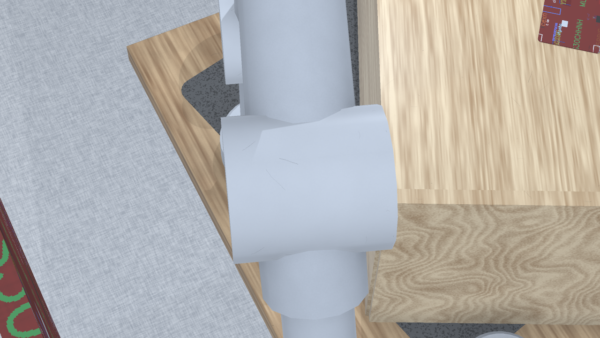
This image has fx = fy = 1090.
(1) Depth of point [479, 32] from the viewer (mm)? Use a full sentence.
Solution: The scene depth at point [479, 32] is 949 mm.
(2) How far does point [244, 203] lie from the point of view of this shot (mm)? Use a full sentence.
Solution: The camera is separated from point [244, 203] by 566 mm.
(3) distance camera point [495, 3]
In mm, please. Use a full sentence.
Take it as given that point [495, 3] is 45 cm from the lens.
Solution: Relative to the camera, point [495, 3] sits at a depth of 450 mm.
